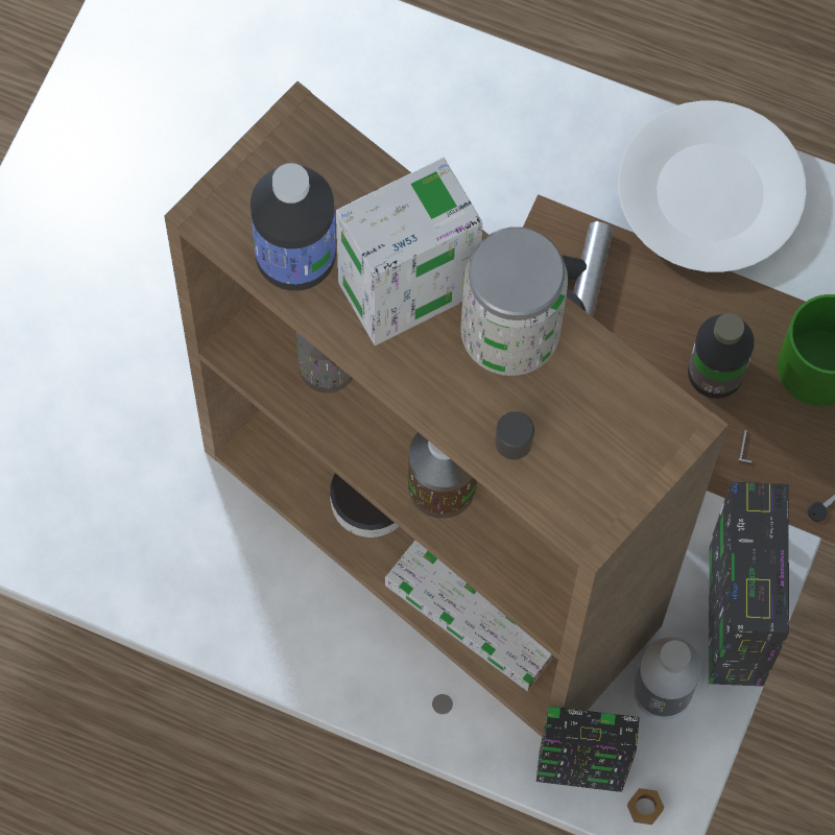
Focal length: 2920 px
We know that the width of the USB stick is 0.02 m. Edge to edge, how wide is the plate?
0.2 m
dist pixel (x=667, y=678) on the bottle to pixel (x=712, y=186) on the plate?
0.6 m
